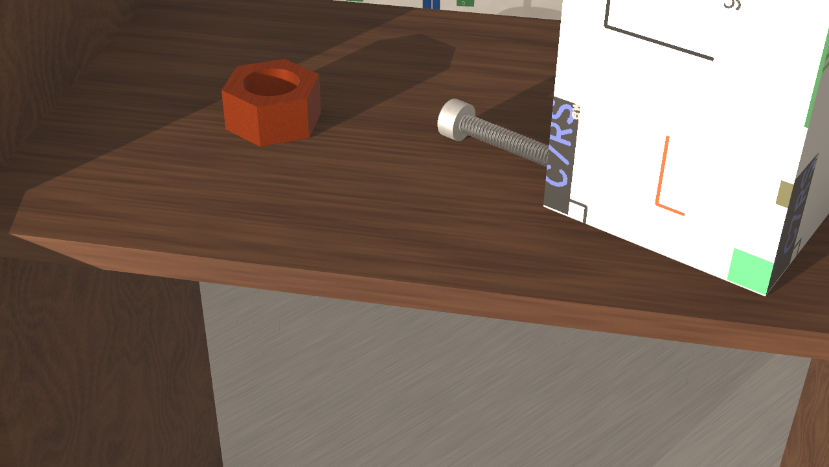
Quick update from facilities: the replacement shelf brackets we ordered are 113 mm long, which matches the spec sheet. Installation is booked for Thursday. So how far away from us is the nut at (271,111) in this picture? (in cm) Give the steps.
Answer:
Physical size: about 2.8 cm
Endpoints: (224, 107), (320, 97)
Size in the image = sqrt((320 - 224)^2 + (107 - 97)^2) = 97 px
Focal length: about 1130 px
Distance from the camera = focal length * physical size / size in the image = 1130 * 2.8 / 97 = 32.6 cm
